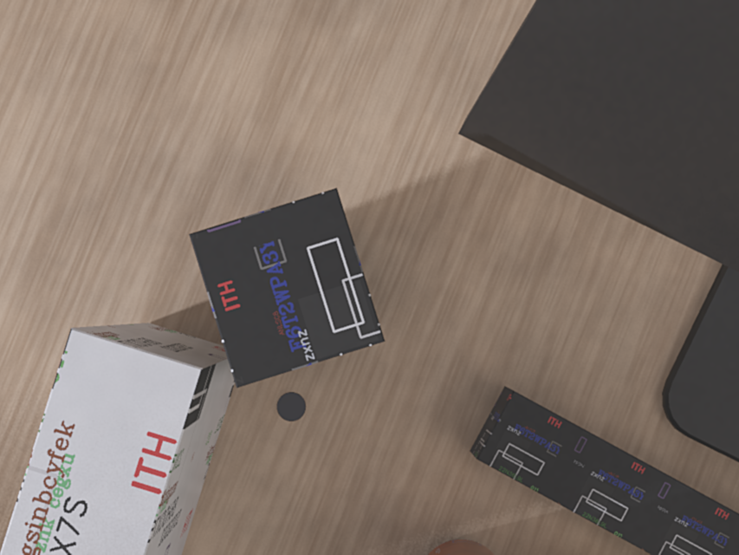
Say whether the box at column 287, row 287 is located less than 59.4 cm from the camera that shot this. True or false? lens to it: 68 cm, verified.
False.
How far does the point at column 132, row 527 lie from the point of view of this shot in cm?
About 67.5 cm.
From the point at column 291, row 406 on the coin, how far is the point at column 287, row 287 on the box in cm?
About 27.4 cm.
